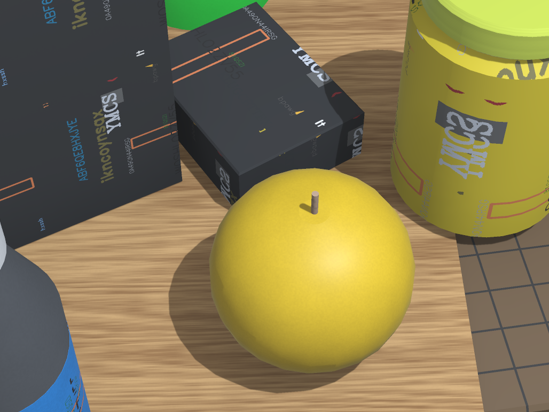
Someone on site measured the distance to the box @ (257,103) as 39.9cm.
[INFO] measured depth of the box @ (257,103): 39.9cm.
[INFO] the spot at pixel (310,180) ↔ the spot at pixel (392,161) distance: 7.1cm.
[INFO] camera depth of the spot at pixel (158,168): 39.4cm.
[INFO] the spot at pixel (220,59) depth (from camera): 41.3cm.
